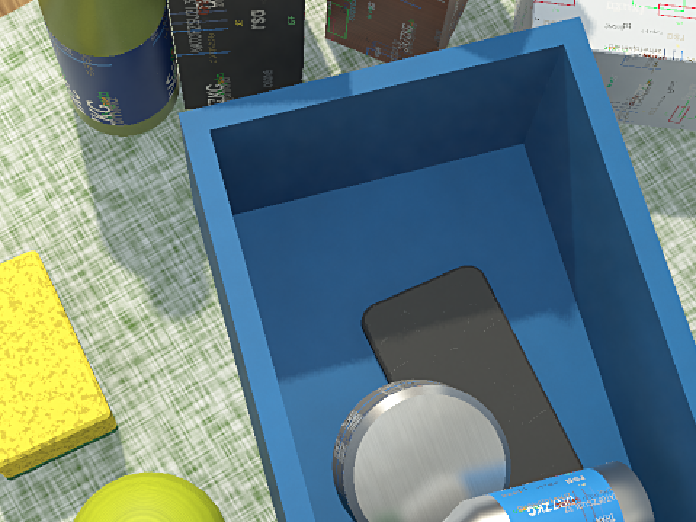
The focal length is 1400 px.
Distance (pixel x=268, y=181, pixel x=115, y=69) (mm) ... 98
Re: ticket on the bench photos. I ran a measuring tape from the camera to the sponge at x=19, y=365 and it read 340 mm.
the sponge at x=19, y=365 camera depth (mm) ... 340
